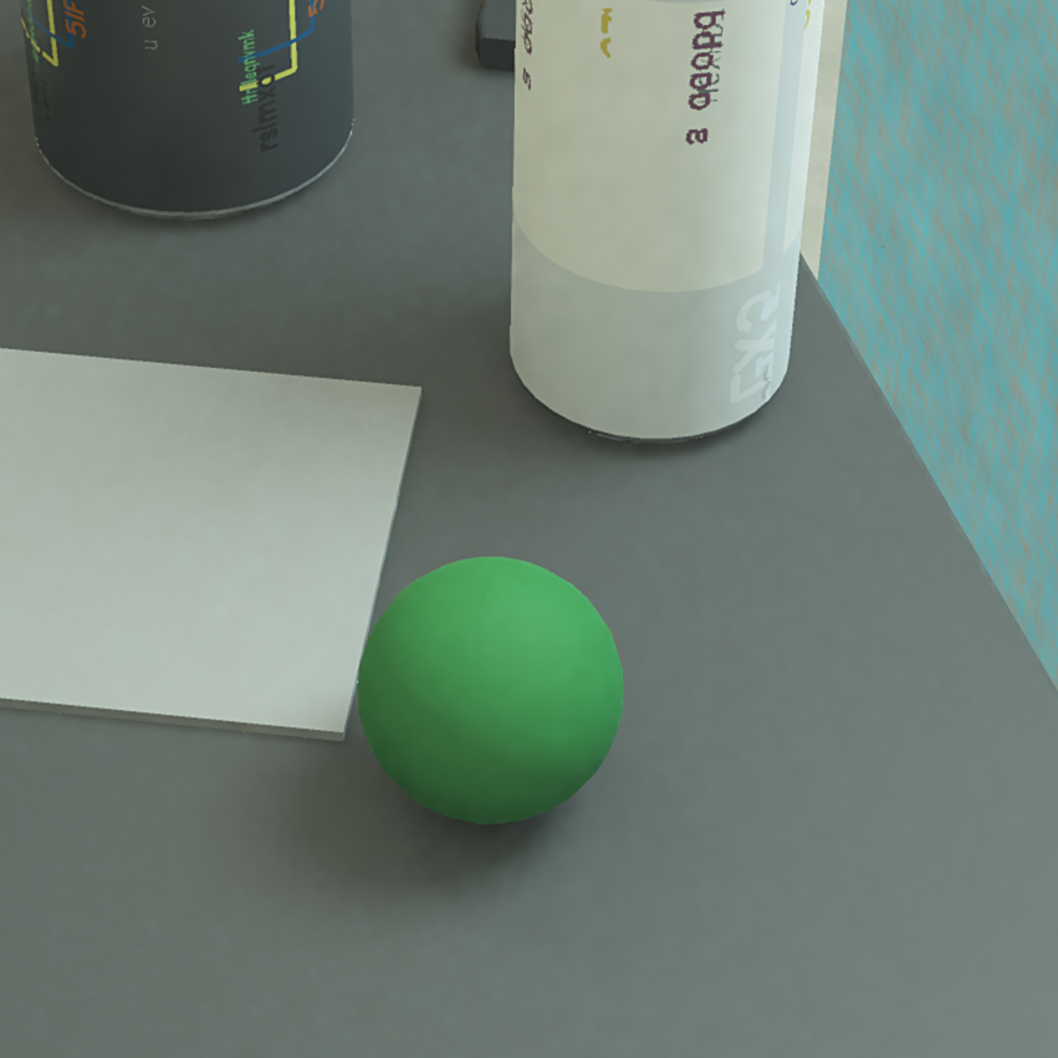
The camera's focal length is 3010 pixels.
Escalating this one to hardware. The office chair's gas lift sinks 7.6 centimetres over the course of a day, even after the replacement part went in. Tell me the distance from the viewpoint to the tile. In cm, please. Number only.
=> 53.5
